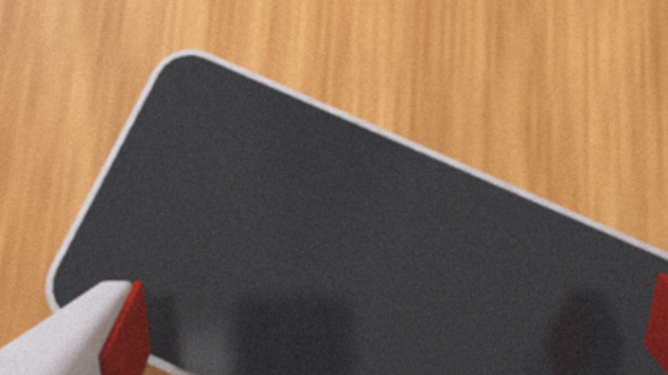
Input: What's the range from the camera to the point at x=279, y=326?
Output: About 146 mm
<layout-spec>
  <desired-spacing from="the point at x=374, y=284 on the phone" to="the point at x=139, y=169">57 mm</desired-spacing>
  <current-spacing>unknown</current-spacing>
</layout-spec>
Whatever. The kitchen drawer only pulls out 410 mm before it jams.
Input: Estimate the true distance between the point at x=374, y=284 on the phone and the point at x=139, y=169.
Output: About 59 mm
